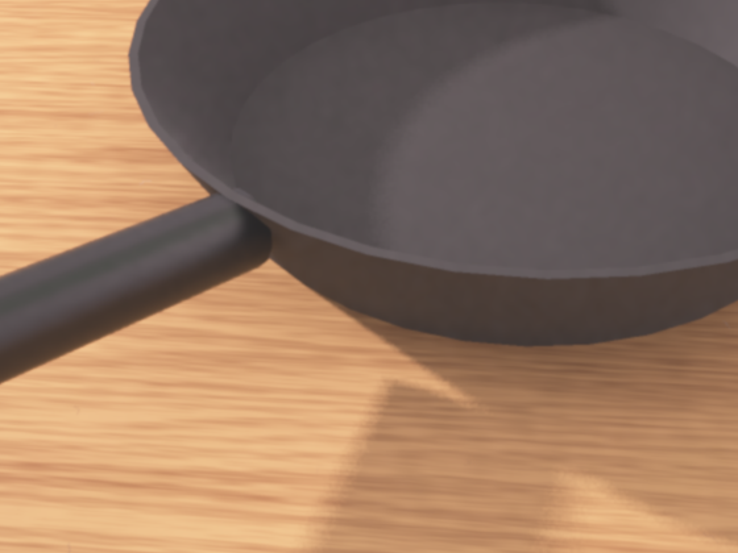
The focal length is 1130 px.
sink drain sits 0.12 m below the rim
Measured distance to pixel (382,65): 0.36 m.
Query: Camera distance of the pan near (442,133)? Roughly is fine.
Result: around 0.33 m
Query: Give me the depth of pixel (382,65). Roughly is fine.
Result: 0.36 m
